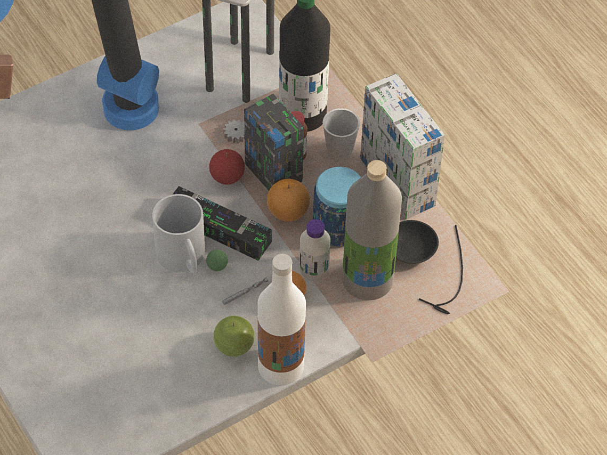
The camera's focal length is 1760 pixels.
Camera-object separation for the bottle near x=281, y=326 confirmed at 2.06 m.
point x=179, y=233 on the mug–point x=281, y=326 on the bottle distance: 0.3 m.
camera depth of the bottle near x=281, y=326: 2.06 m.
